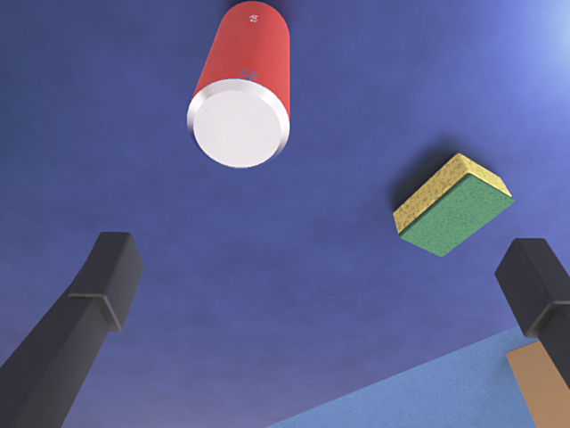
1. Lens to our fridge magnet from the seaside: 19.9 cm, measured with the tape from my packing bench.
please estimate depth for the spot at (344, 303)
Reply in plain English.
53.9 cm, roughly.
